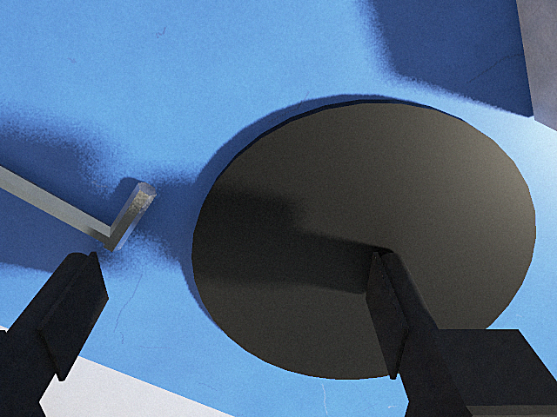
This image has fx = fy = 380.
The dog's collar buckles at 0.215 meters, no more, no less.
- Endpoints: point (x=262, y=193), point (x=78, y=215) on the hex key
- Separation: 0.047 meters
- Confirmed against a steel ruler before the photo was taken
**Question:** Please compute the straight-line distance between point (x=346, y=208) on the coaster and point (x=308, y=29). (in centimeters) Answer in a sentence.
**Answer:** I get 4.1 cm.

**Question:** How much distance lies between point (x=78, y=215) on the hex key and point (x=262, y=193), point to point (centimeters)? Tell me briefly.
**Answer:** From what you told me, 4.7 cm.

